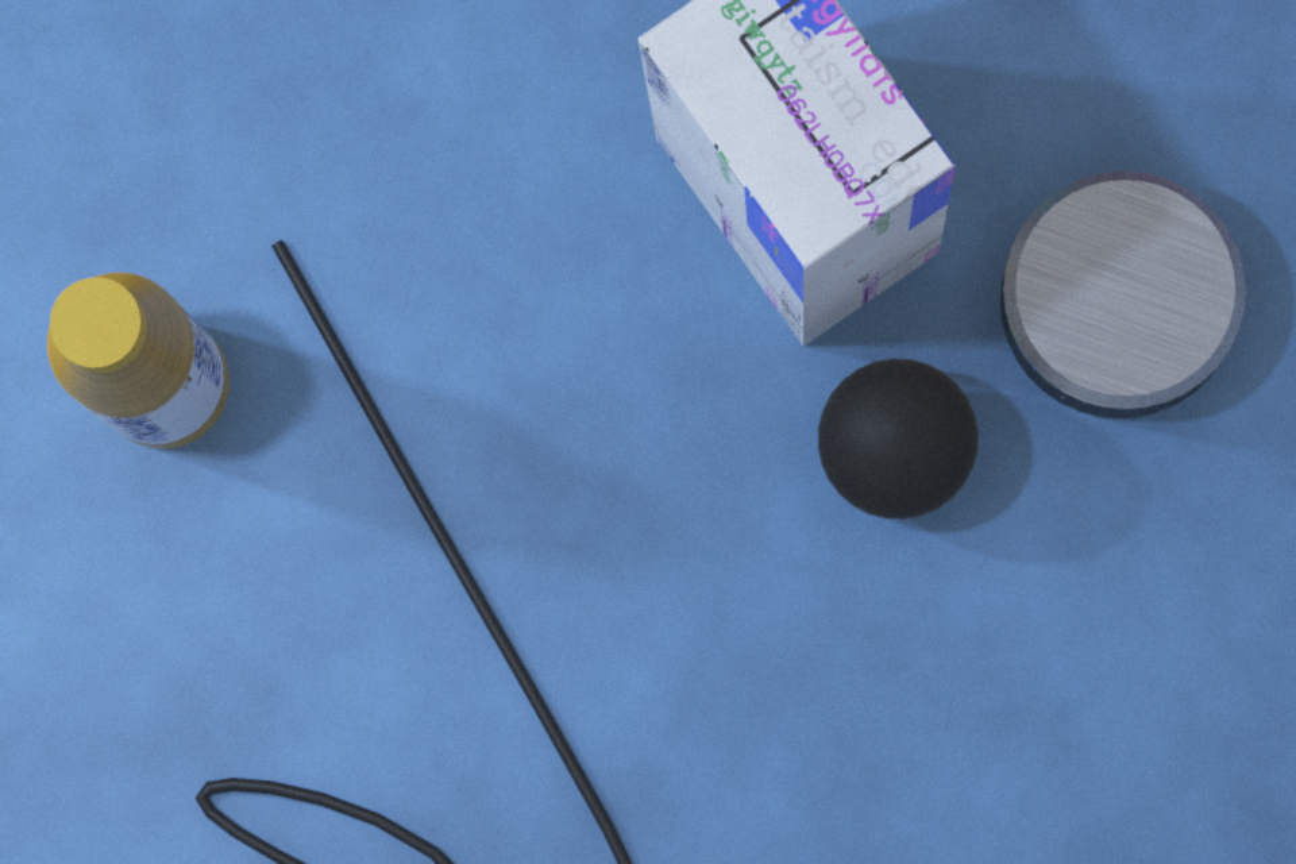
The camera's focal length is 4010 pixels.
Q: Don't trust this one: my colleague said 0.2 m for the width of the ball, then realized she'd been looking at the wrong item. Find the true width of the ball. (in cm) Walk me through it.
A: Distance ≈ 140.2 cm
Endpoints: (818, 438), (978, 438)
Span in the image = 978 - 818 = 160 px
Actual span = distance × span in the image / focal length = 140.2 × 160 / 4010 = 5.6 cm
